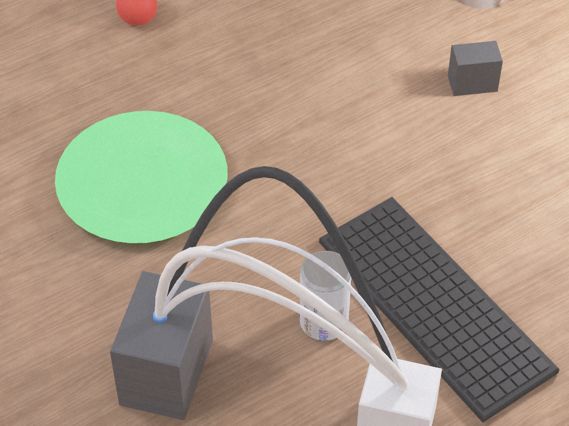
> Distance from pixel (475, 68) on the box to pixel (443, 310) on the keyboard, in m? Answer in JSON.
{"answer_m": 0.42}
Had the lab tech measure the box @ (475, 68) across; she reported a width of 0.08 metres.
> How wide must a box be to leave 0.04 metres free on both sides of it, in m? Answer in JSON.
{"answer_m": 0.16}
